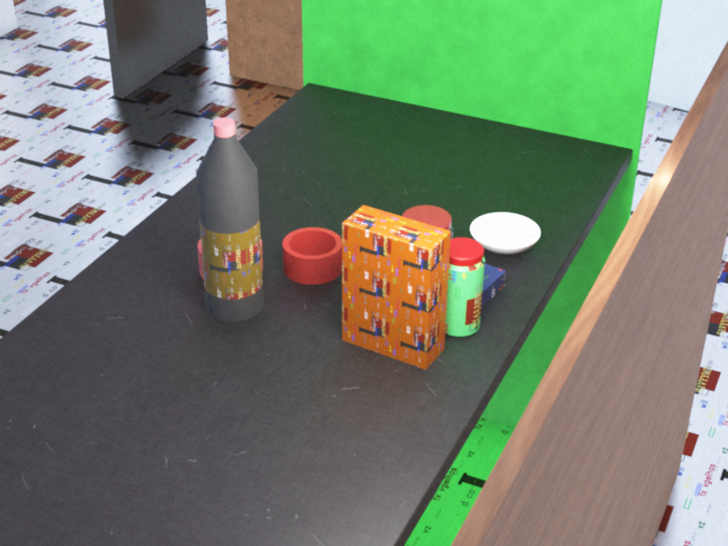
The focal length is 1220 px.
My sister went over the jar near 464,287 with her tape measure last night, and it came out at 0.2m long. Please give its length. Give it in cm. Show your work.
Physical size = 20.0 cm (your figure)
No estimate is needed, so the answer is 20.0 cm.
